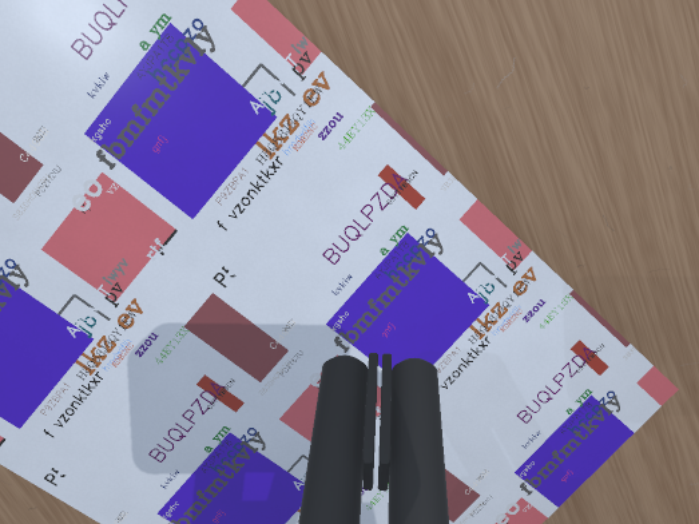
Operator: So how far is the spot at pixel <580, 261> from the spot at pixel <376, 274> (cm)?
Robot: About 8 cm, straight-line.
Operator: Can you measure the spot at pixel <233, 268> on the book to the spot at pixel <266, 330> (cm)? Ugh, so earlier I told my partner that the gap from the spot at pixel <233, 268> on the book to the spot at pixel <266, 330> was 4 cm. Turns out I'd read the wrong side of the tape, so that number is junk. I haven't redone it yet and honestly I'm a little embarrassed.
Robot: Around 2 cm, point to point.
